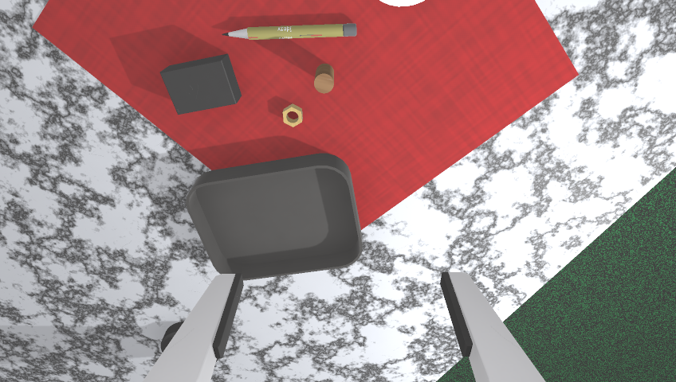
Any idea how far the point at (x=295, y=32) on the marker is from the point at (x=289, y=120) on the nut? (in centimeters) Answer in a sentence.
The segment joining the point at (x=295, y=32) on the marker and the point at (x=289, y=120) on the nut has a length of 8.9 centimetres.
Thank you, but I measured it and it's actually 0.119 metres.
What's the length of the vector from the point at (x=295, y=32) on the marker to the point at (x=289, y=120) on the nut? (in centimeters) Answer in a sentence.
From the point at (x=295, y=32) on the marker to the point at (x=289, y=120) on the nut it is 11.9 centimetres.
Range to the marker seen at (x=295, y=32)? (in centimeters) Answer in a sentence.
Relative to the camera, the marker seen at (x=295, y=32) sits at a depth of 47.9 centimetres.
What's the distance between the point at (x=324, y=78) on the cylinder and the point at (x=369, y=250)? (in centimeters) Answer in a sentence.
The straight-line distance between the point at (x=324, y=78) on the cylinder and the point at (x=369, y=250) is 32.9 centimetres.
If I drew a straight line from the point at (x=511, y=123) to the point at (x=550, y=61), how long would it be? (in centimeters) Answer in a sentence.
The direct distance between the point at (x=511, y=123) and the point at (x=550, y=61) works out to 9.3 centimetres.
